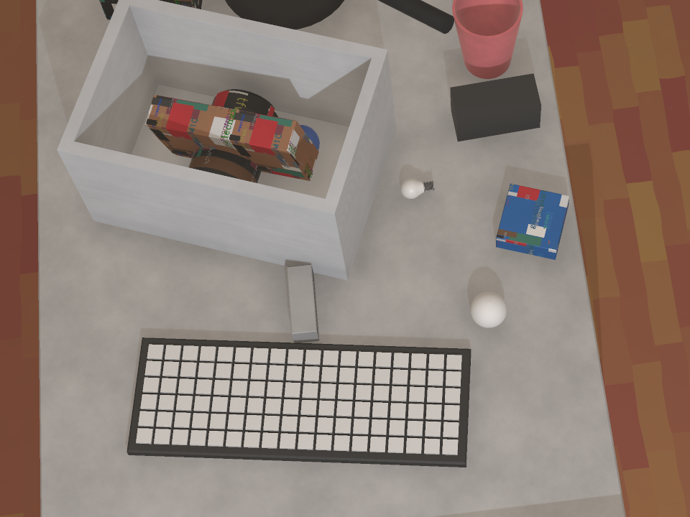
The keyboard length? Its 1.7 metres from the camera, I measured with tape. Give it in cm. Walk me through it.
Distance ≈ 170.0 cm, as given
Opposite edges: (134, 396), (467, 408)
Span in pixels = √((467 − 134)² + (408 − 396)²) = 333 px
Focal length ≈ 1580 px
Physical span = distance × span in pixels / focal length = 170.0 × 333 / 1580 = 35.8 cm
